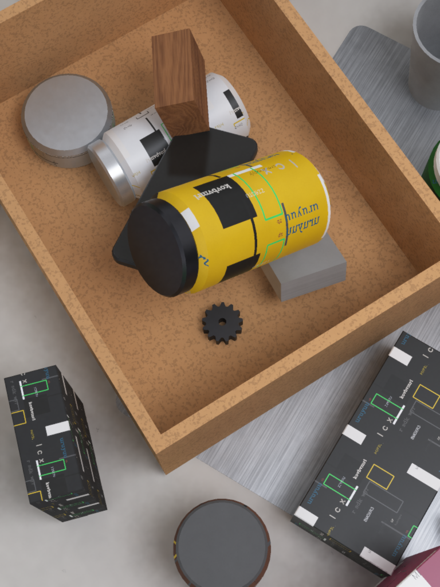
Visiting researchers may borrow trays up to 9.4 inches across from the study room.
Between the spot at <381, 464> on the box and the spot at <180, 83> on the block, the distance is 14 inches.
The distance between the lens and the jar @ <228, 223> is 30.2 inches.
